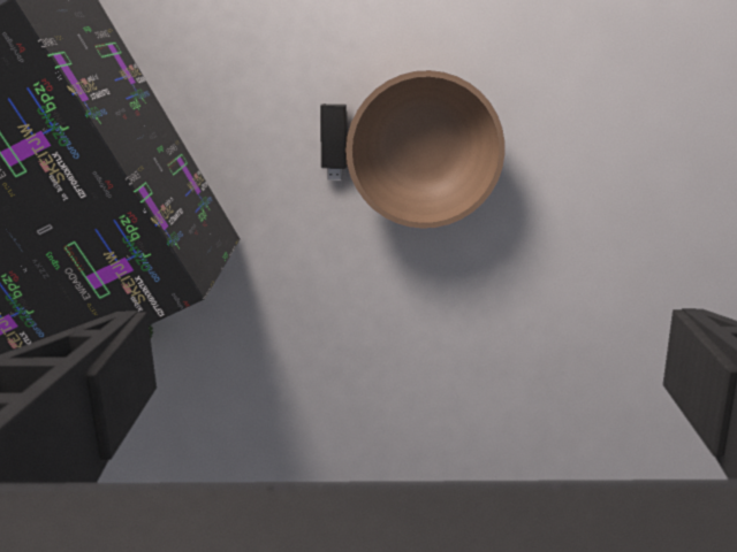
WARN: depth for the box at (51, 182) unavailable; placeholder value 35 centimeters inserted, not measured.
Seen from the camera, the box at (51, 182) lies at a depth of 32 centimeters.
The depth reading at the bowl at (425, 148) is 39 centimeters.
